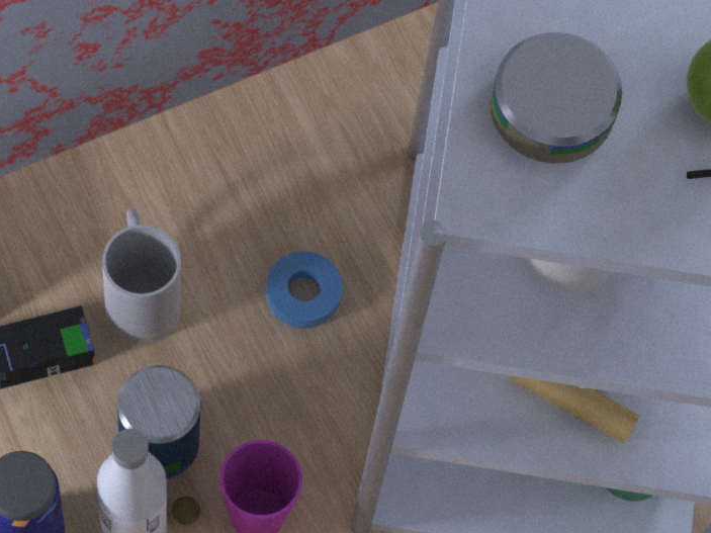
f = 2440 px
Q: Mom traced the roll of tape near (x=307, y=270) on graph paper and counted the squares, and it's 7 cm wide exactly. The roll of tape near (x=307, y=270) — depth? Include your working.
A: Actual span = 7.0 cm (from the question)
Edges: (267, 285), (341, 294)
Span in pixels = √((341 - 267)² + (294 - 285)²) = 75 px
Distance from the camera = focal length · actual span / span in pixels = 2440 · 7.0 / 75 = 227.7 cm
